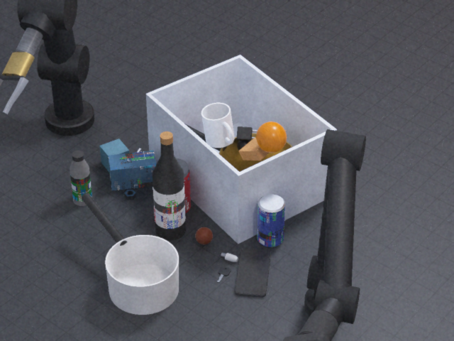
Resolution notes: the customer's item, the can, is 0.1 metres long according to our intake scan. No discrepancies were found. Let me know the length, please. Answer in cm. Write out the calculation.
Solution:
True size ≈ 10.0 cm (as stated)
No estimate is needed, so the answer is 10.0 cm.
